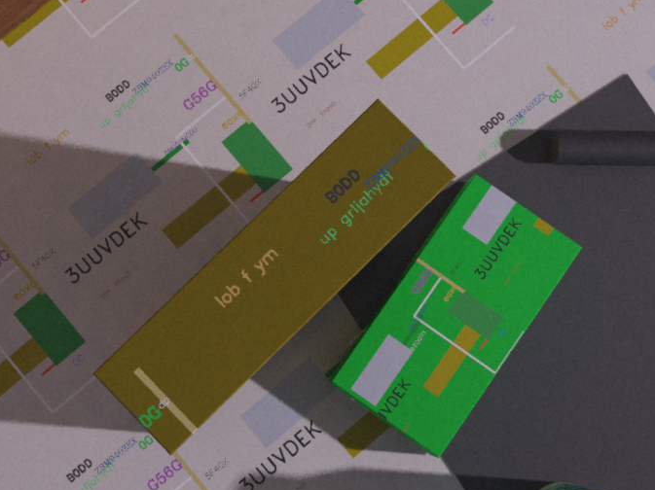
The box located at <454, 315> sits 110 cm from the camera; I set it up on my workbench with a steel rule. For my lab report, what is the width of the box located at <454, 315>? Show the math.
Depth = 110.0 cm (from the question)
Opposite edges: (400, 277), (509, 353)
Size in the image = √((509 - 400)² + (353 - 277)²) = 133 px
Focal length ≈ 1370 px
True size = depth × size in the image / focal length = 110.0 × 133 / 1370 = 10.7 cm
